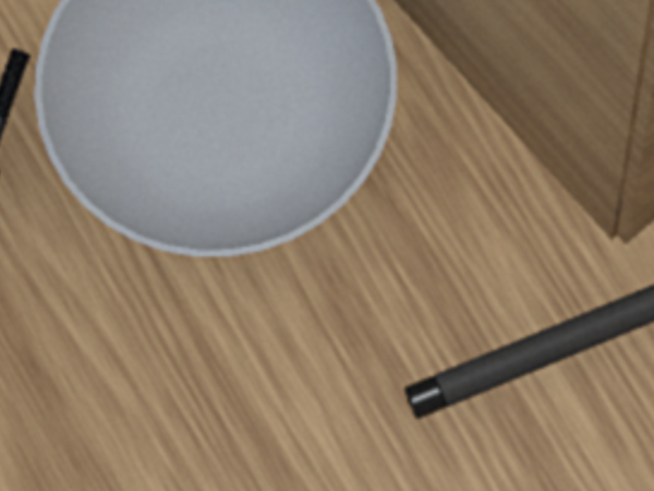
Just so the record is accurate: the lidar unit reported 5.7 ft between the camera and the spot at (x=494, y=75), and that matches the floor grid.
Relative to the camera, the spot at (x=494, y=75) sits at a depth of 5.7 ft.
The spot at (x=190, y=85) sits 5.9 ft from the camera.
